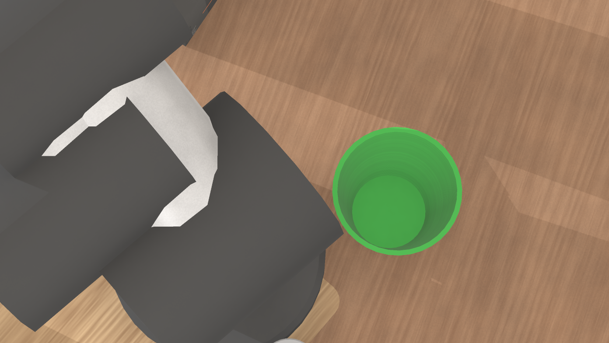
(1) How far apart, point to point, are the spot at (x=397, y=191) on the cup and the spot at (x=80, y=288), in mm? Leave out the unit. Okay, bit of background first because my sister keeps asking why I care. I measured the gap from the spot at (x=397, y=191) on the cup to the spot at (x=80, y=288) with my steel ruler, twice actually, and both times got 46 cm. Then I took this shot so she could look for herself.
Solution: 460
